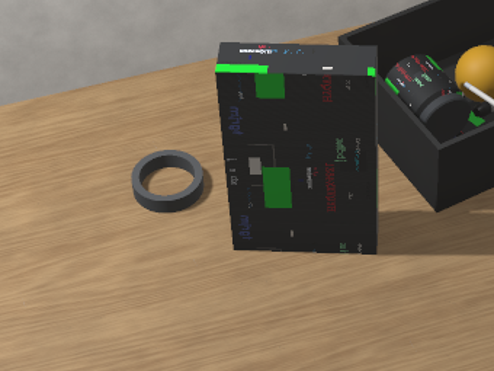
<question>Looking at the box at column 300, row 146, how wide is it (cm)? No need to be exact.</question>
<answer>19</answer>
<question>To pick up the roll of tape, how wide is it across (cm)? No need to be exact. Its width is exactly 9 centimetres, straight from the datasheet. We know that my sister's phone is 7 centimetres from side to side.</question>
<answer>9</answer>
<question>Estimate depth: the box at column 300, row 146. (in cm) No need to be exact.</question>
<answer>190</answer>
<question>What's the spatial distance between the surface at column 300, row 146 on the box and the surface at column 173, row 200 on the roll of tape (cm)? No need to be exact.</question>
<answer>25</answer>
